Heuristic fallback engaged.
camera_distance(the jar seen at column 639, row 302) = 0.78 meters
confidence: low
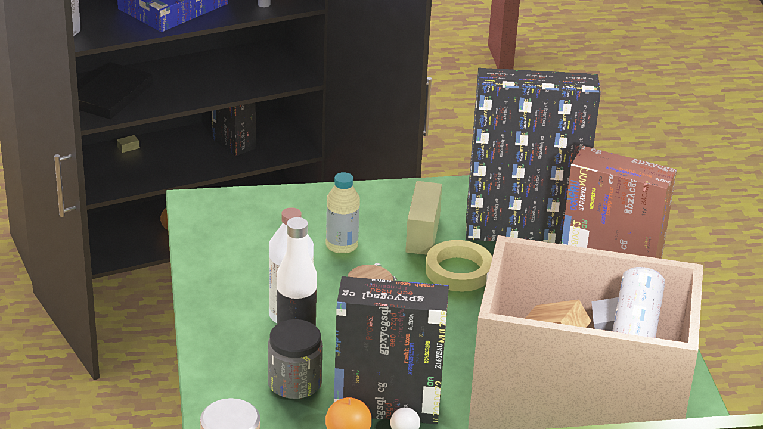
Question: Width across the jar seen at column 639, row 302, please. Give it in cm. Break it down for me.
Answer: Depth ≈ 234.3 cm
Opposite edges: (618, 297), (660, 305)
Size in pixels = √((660 − 618)² + (305 − 297)²) = 43 px
Focal length ≈ 1670 px
Physical size = depth × size in pixels ÷ focal length = 234.3 × 43 ÷ 1670 = 6.0 cm
